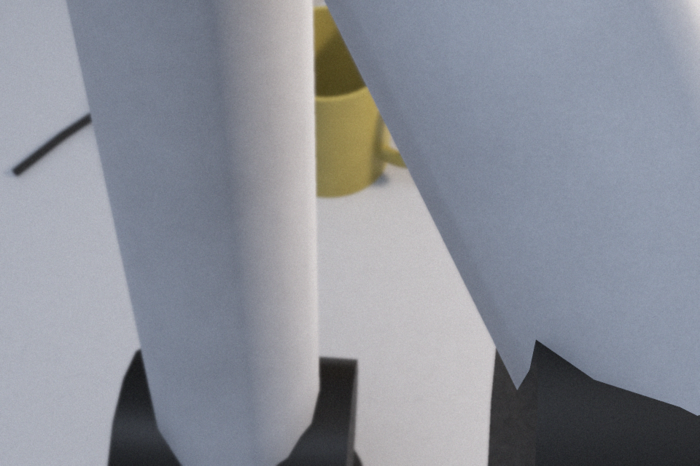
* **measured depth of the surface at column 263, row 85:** 0.257 metres
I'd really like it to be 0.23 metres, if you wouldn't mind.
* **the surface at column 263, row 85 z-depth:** 0.257 metres
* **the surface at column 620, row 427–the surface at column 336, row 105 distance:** 0.395 metres
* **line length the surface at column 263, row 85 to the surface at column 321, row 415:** 0.17 metres
